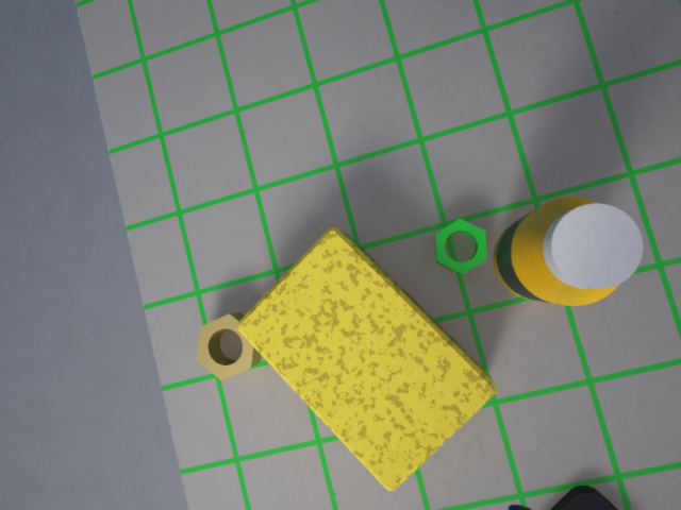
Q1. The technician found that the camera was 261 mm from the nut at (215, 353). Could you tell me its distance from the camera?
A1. 261 mm

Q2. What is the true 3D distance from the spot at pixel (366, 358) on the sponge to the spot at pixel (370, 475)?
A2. 72 mm

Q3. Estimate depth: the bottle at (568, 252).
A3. 161 mm

